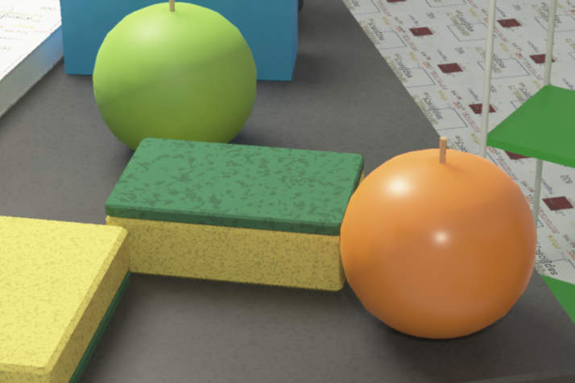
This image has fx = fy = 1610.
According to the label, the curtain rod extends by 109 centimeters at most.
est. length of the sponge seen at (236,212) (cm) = 10
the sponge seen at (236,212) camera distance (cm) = 65
